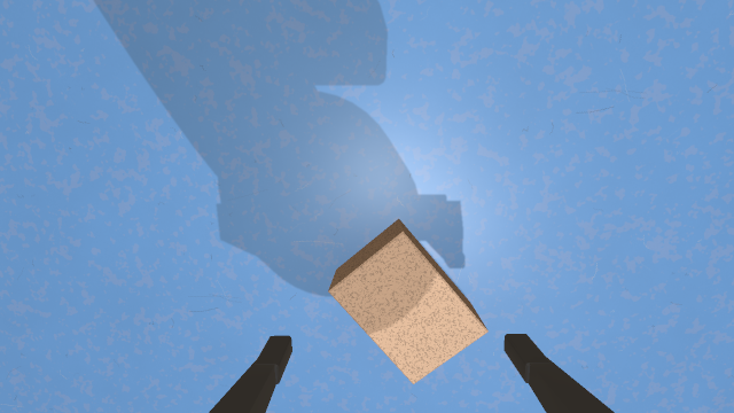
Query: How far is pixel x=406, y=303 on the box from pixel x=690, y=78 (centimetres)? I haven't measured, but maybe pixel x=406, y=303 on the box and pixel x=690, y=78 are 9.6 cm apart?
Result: 17.5
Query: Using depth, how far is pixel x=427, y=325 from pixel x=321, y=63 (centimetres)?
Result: 13.8
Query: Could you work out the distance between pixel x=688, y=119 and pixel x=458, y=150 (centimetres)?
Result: 11.3
